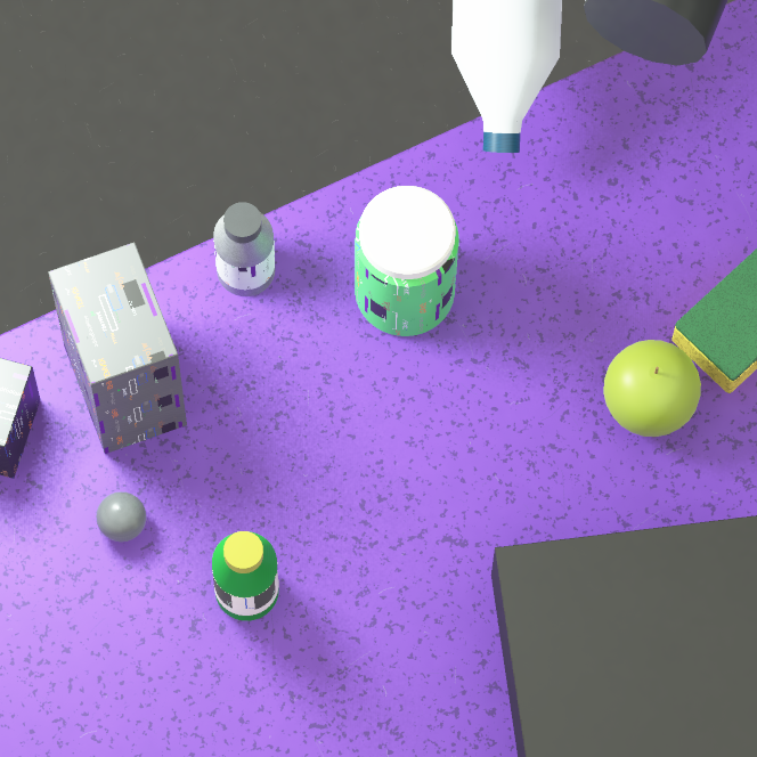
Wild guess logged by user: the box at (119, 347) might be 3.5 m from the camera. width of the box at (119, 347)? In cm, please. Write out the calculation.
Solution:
Distance from the camera ≈ 262.6 cm
Edge pixels: (72, 365), (167, 330)
Apparent span = √((167 − 72)² + (365 − 330)²) = 101 px
Focal length ≈ 3430 px
True span = distance from the camera × apparent span / focal length = 262.6 × 101 / 3430 = 7.7 cm
